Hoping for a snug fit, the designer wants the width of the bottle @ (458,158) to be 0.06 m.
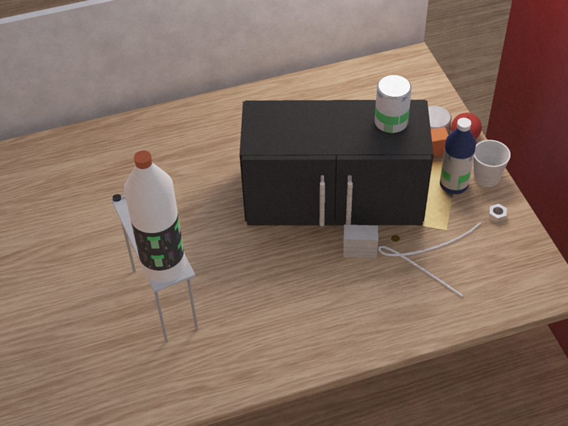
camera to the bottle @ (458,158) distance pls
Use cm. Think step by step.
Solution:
Real size ≈ 6.8 cm
Opposite edges: (444, 153), (473, 158)
Size in pixels = sqrt((473 - 444)^2 + (158 - 153)^2) = 29 px
Focal length ≈ 960 px
Distance = focal length * real size / size in pixels = 960 * 6.8 / 29 = 225.1 cm
